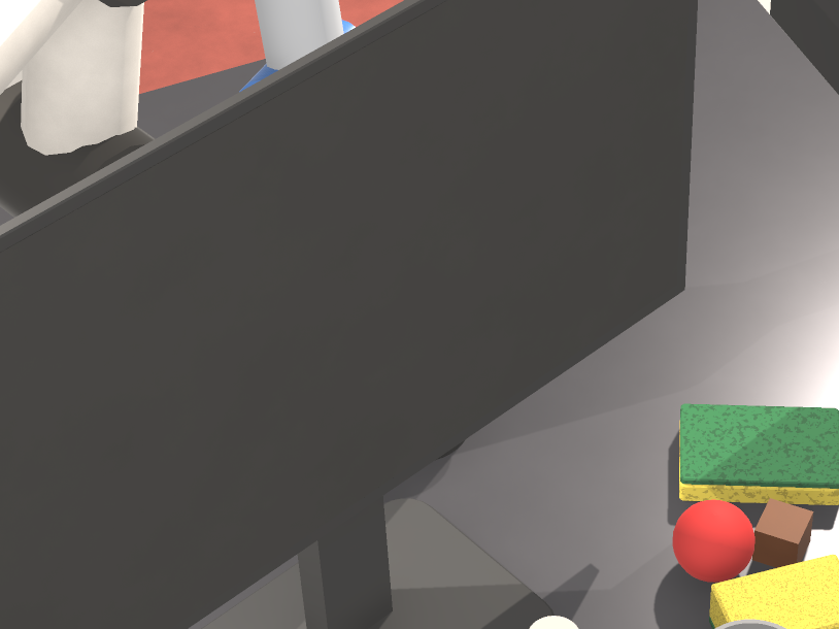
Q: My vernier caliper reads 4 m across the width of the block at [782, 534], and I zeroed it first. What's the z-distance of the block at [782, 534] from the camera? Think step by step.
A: 4 m can't be right, so I'll go by the picture.
True span: about 4.0 cm
Opposite edges: (755, 527), (808, 544)
Apparent span = sqrt((808 - 755)^2 + (544 - 527)^2) = 56 px
Focal length: about 2410 px
Depth = focal length * true span / apparent span = 2410 * 4.0 / 56 = 172.1 cm
